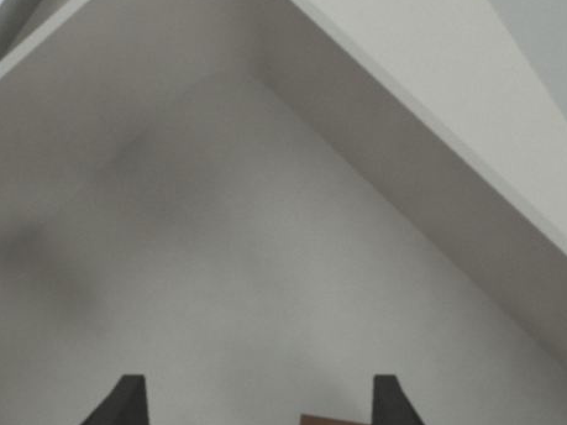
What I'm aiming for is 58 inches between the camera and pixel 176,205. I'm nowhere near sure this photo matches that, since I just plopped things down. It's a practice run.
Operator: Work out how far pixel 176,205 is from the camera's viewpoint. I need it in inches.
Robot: 6.4 inches
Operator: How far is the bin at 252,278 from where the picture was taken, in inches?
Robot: 6.2 inches
